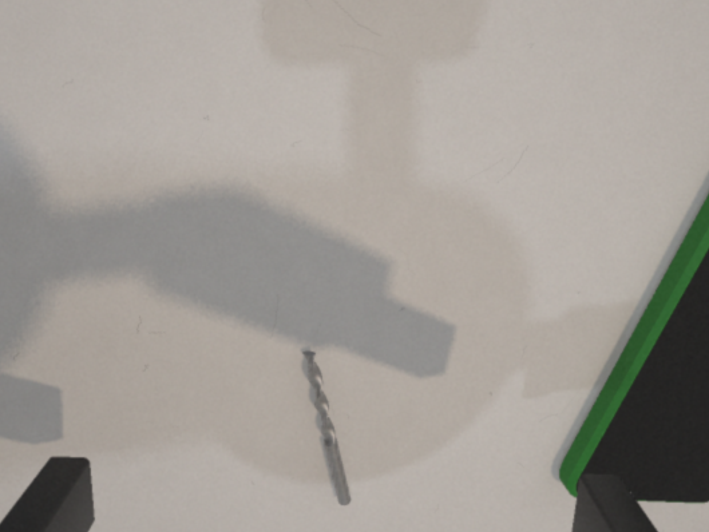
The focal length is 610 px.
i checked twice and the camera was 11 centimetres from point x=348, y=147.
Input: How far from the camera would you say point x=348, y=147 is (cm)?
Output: Point x=348, y=147 is at a depth of 11 centimetres.
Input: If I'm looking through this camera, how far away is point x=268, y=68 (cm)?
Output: The camera sees point x=268, y=68 at a depth of 10 centimetres.
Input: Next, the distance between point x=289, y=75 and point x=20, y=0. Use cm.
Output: The Euclidean distance from point x=289, y=75 to point x=20, y=0 measures 4.2 centimetres.
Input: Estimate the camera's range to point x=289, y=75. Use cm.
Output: Relative to the camera, point x=289, y=75 sits at a depth of 10.1 centimetres.
